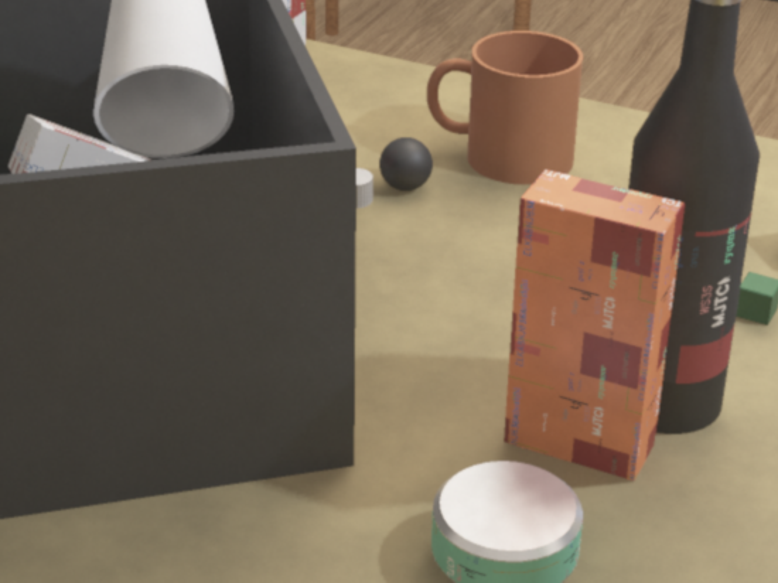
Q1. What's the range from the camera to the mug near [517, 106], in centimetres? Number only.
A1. 127.7

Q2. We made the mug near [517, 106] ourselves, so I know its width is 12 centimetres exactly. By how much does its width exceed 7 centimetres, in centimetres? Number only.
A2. 5

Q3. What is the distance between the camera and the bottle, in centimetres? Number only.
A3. 91.5

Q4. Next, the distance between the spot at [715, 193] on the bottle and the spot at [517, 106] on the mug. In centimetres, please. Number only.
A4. 34.2

